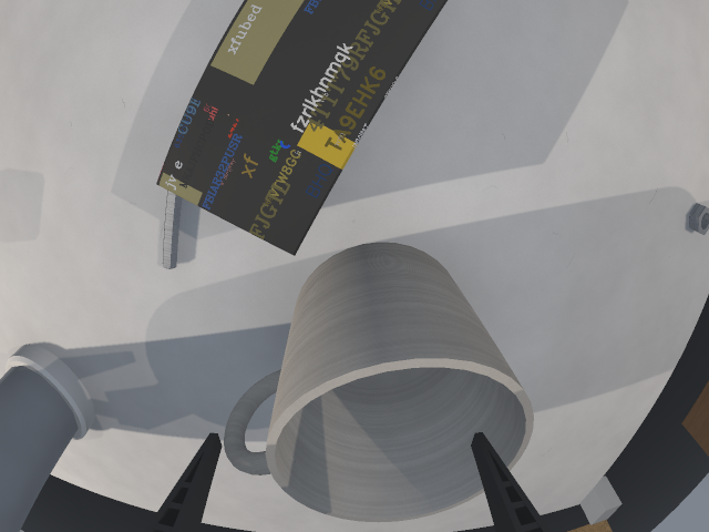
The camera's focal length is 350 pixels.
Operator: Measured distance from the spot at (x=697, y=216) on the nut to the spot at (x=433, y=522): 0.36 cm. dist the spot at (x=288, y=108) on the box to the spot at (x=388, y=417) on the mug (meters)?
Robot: 0.157 meters
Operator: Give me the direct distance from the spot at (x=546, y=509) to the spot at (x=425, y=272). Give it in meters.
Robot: 0.381 meters
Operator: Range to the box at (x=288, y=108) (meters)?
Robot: 0.092 meters
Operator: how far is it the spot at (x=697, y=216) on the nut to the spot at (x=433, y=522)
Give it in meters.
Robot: That 0.36 cm doesn't fit this picture. I'd estimate 0.357 meters.
